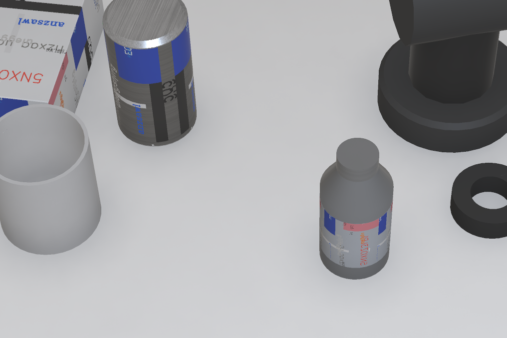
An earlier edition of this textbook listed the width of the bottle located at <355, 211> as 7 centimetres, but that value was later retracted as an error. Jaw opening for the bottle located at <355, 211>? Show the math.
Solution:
Distance ≈ 106.9 cm
Edges: (319, 207), (392, 209)
Span in pixels = √((392 - 319)² + (209 - 207)²) = 73 px
Focal length ≈ 1480 px
Physical span = distance × span in pixels / focal length = 106.9 × 73 / 1480 = 5.3 cm
